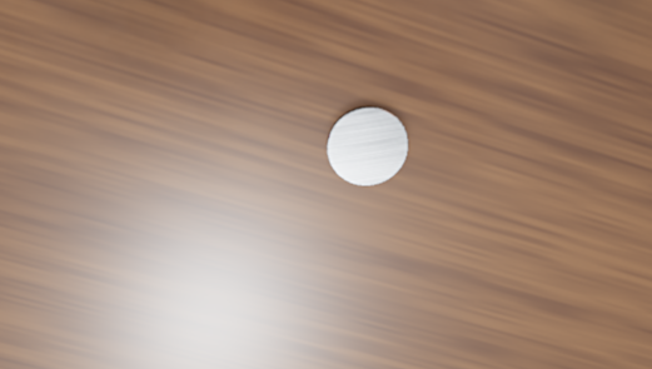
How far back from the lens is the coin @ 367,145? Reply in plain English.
That's 160 mm.

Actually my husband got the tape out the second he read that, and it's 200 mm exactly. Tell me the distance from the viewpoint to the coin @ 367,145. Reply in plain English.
No need to estimate: it's 200 mm.

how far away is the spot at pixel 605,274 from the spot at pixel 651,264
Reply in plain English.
14 mm

